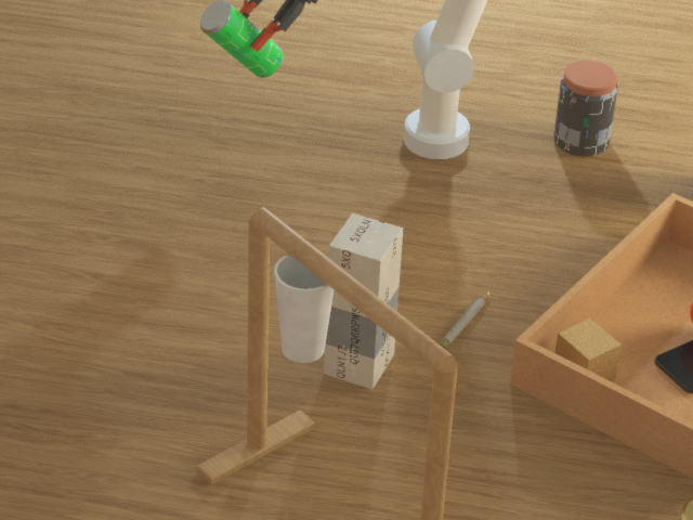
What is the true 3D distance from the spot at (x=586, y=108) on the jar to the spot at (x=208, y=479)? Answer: approx. 0.9 m
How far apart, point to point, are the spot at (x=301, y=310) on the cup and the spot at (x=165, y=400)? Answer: approx. 0.4 m
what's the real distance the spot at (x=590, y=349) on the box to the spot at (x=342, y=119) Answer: approx. 0.7 m
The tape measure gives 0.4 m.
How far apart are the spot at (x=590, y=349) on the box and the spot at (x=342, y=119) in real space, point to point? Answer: 0.4 m
